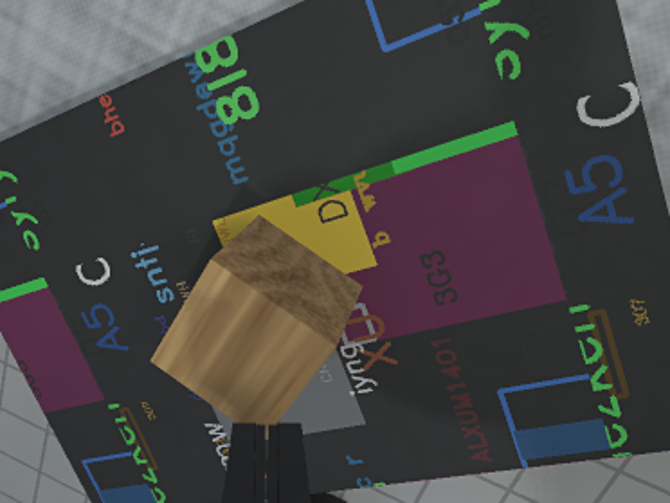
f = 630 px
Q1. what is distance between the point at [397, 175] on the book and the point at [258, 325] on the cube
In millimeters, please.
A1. approximately 57 mm

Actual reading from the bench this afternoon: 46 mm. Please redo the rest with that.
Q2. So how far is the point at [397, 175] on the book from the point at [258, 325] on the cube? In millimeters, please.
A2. 46 mm

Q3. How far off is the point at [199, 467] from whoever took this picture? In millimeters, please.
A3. approximately 187 mm

